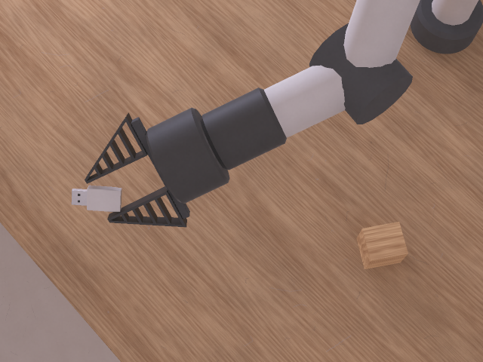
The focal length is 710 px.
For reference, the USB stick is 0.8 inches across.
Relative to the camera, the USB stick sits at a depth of 22.9 inches.
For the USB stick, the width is 0.8 inches.
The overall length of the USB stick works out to 1.6 inches.
